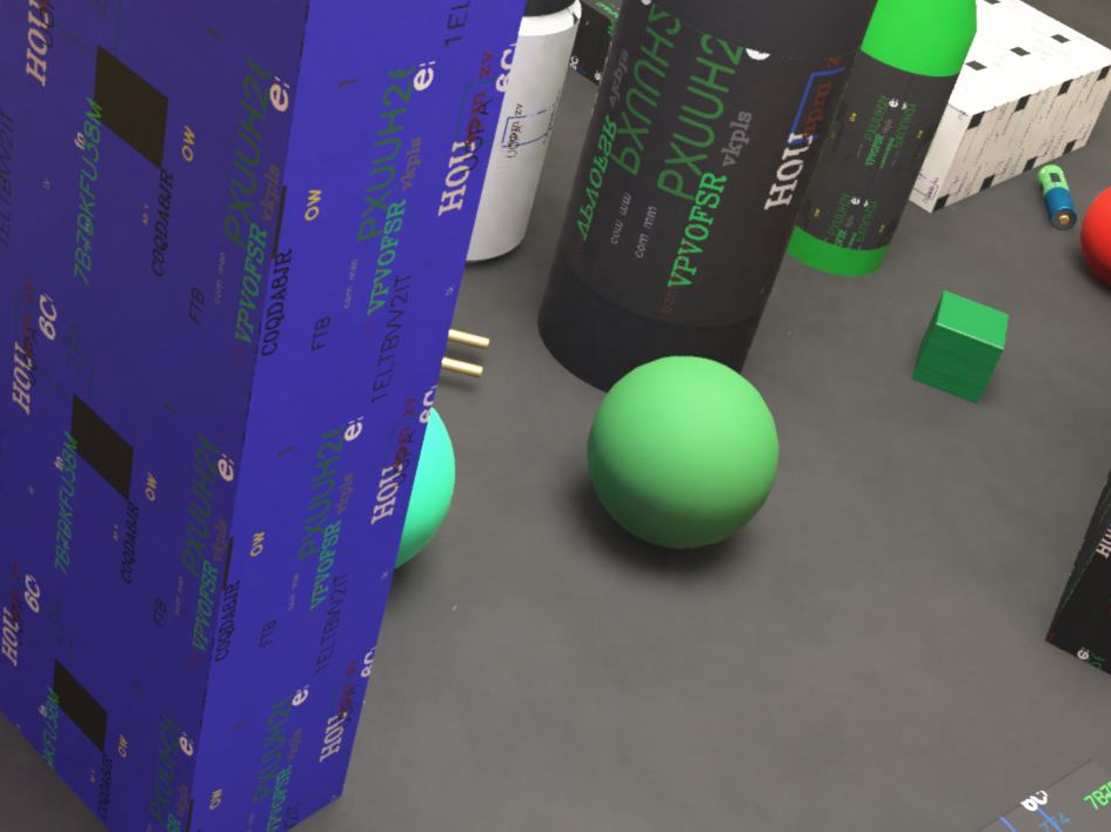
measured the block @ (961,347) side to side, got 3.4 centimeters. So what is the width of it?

3.4 centimeters

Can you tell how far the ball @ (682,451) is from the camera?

53.6 centimeters

